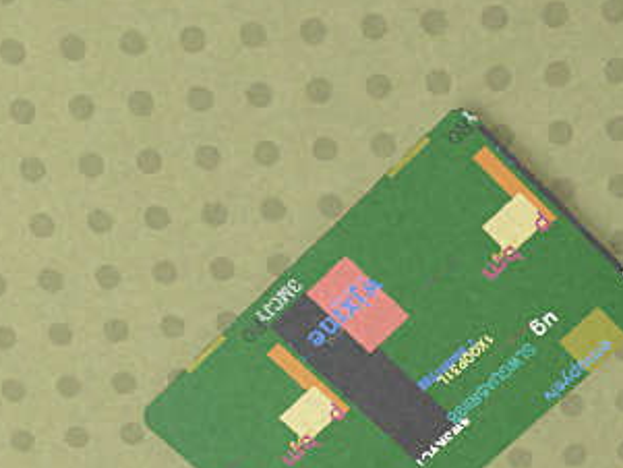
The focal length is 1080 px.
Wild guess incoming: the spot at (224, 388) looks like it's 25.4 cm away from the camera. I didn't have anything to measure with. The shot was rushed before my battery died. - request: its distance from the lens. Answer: 20.9 cm
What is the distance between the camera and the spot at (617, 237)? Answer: 19.3 cm
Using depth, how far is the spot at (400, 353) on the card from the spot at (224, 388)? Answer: 3.4 cm
